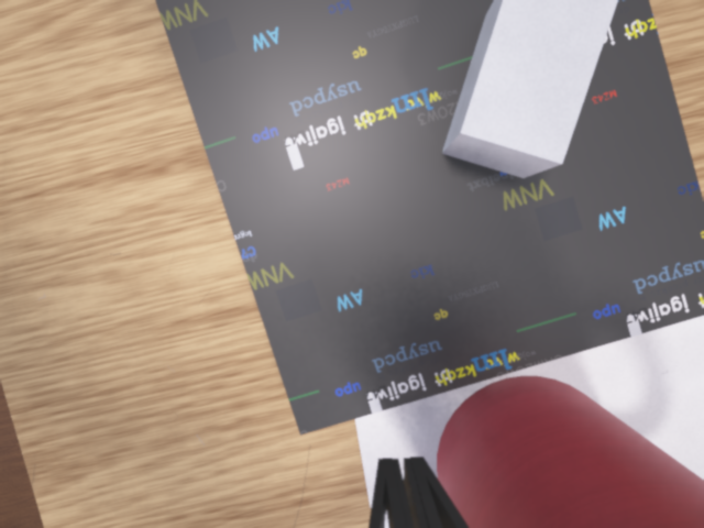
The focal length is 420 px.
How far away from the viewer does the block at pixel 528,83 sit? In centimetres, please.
About 12 centimetres.
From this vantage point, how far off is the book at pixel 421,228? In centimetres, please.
Somewhere near 15.3 centimetres.
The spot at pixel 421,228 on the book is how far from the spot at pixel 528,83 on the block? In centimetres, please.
5.6 centimetres or so.
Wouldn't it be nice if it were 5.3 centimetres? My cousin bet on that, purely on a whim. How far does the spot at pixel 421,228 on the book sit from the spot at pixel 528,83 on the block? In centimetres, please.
Close to 5.6 centimetres.
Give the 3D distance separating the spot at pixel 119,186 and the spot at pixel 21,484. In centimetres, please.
Just about 136 centimetres.
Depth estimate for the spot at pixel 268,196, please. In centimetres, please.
I'd estimate 15.4 centimetres.
